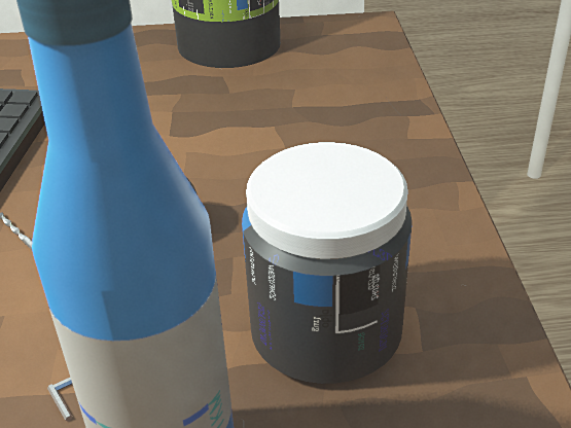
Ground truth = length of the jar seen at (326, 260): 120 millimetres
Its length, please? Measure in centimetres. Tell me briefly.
12 cm.
